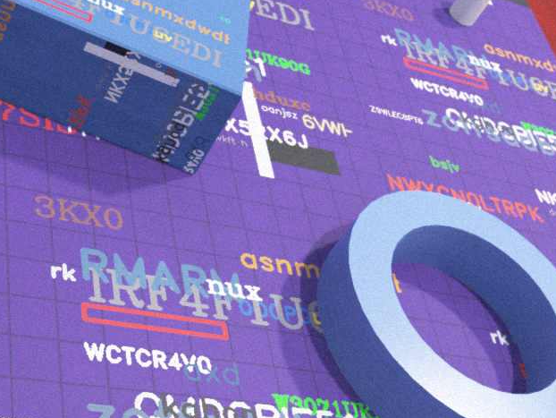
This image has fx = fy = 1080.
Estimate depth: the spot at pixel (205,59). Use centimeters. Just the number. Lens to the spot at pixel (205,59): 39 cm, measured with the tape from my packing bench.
39
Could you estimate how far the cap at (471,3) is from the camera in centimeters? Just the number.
59.1
